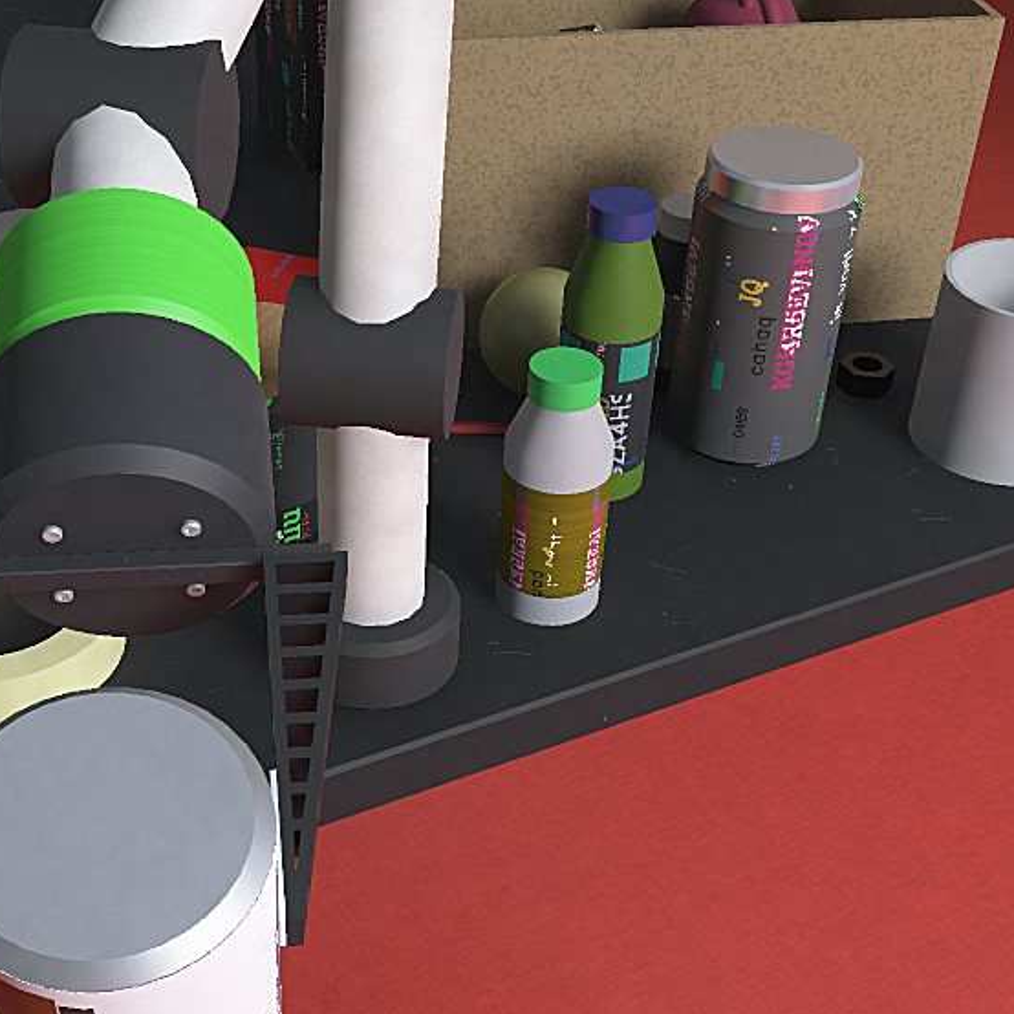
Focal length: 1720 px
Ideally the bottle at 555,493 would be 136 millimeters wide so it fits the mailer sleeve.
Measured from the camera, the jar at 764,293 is 792 millimeters away.
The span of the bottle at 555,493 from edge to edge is 44 millimeters.
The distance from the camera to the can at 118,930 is 314 millimeters.
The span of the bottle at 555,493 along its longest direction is 122 millimeters.
